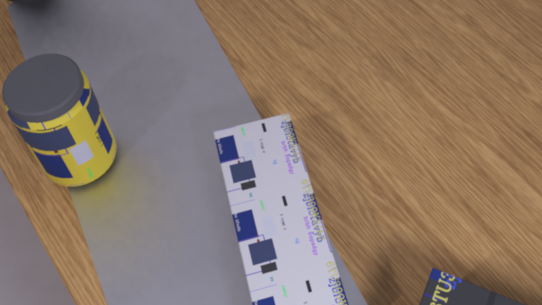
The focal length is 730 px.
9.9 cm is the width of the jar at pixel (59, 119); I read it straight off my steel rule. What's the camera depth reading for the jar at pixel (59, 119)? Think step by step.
Real span = 9.9 cm (from the question)
Edges: (24, 141), (96, 98)
Span in the image = sqrt((96 - 24)**2 + (141 - 98)**2) = 84 px
Depth = focal length * real span / span in the image = 730 * 9.9 / 84 = 86.0 cm
